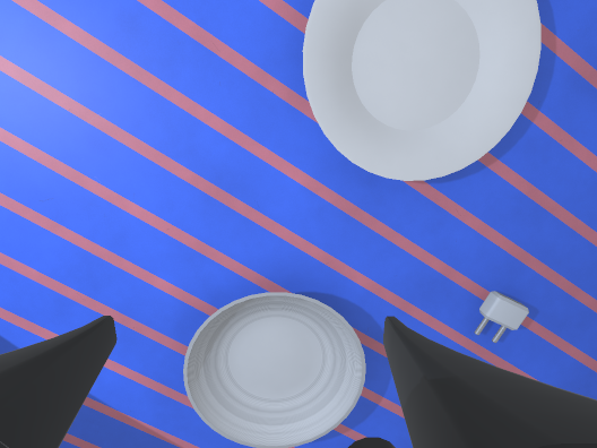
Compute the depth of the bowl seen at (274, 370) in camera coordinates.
33.7 cm.

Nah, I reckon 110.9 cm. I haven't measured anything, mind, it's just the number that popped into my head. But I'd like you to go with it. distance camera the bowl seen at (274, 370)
33.7 cm.

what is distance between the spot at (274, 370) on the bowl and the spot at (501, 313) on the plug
20.2 cm.

